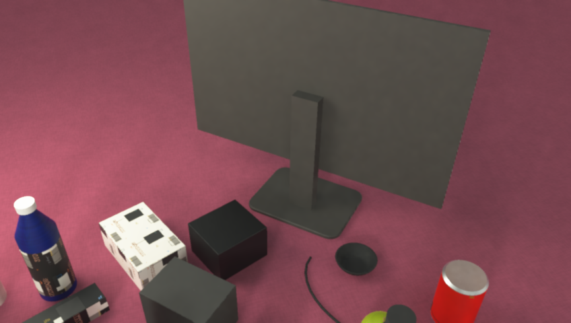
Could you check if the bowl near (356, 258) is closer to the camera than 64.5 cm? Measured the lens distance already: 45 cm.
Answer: yes
